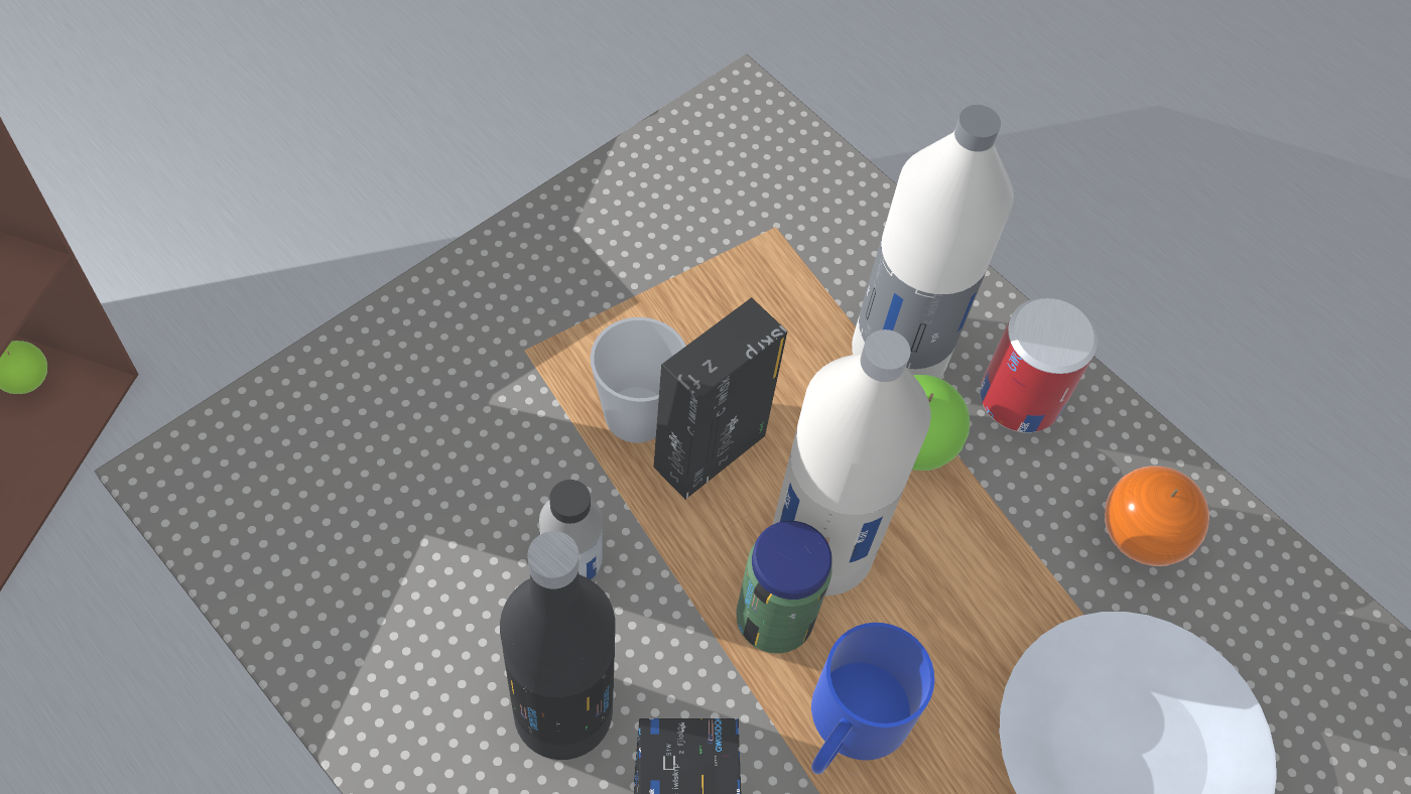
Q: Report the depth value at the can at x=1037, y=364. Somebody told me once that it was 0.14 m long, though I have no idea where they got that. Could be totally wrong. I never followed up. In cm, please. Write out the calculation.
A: True size ≈ 12.3 cm
Endpoints: (1006, 427), (1069, 302)
Size in the image = √((1069 − 1006)² + (427 − 302)²) = 140 px
Focal length ≈ 1450 px
Distance from the camera = focal length × true size / size in the image = 1450 × 12.3 / 140 = 127.4 cm
